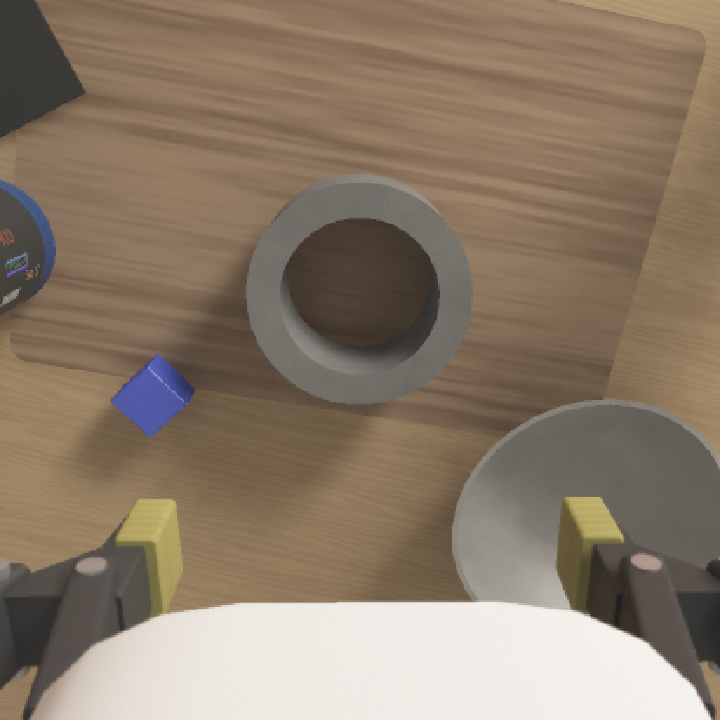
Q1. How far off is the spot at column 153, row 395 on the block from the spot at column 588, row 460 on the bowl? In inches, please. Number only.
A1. 9.6

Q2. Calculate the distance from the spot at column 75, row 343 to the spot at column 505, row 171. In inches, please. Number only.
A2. 9.7

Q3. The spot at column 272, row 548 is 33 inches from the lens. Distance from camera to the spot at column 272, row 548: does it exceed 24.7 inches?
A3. Yes

